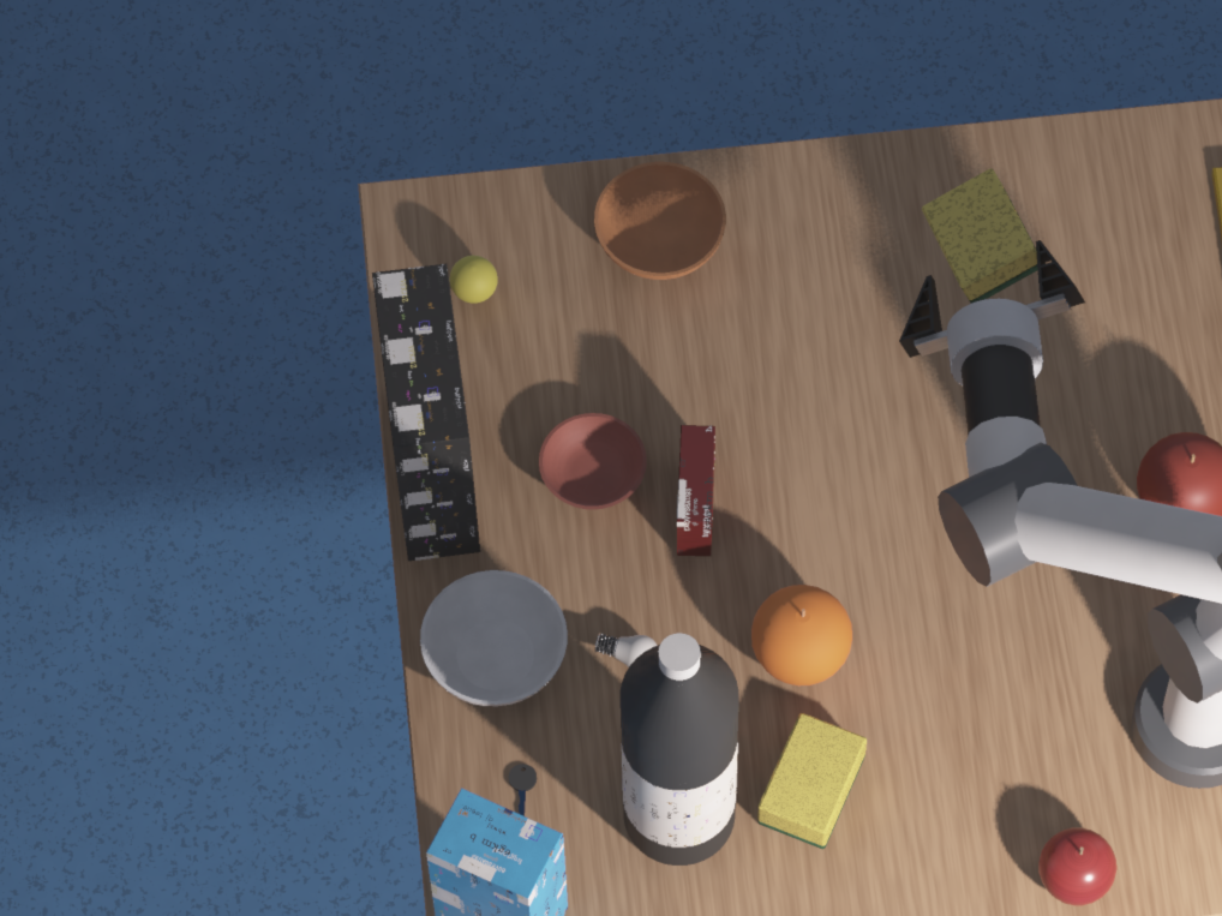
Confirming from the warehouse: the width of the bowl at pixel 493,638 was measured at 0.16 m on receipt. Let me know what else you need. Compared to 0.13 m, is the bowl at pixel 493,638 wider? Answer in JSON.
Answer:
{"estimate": true}
